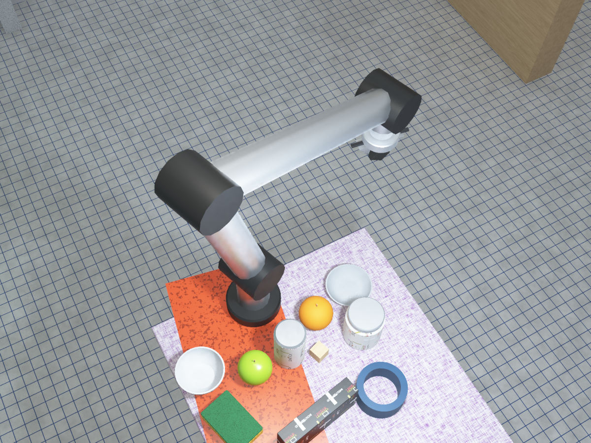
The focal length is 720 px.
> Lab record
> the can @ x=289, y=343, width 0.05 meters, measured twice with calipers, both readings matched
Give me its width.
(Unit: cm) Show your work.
True size = 5.0 cm (from the question)
Answer: 5.0 cm
